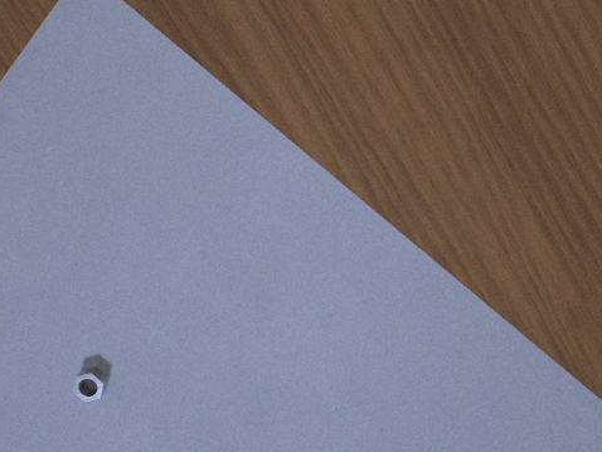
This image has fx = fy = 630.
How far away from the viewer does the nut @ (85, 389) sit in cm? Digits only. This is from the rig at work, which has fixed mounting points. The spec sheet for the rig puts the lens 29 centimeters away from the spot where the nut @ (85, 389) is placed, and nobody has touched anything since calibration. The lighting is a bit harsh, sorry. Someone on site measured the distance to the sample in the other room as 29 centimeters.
29
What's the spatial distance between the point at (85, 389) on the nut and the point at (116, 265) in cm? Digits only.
6
